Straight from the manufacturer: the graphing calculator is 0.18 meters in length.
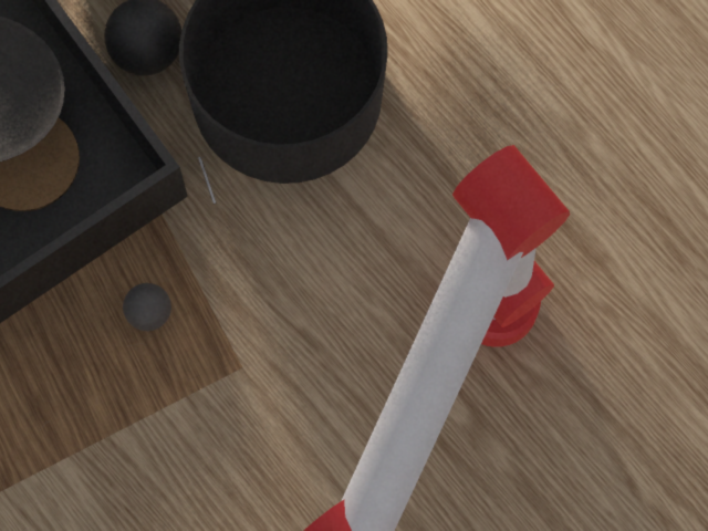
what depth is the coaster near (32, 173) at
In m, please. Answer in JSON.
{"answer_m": 1.47}
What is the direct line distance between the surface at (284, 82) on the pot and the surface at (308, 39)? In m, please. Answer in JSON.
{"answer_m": 0.04}
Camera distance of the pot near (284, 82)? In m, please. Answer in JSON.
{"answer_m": 1.5}
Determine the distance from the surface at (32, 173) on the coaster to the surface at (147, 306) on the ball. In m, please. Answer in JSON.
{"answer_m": 0.17}
